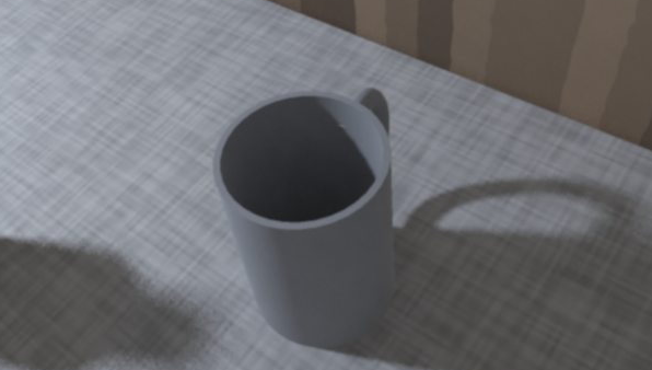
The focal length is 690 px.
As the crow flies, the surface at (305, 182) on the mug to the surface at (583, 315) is 0.147 m.
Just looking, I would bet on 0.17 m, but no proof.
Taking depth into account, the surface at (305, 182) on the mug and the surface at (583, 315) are 0.147 m apart.
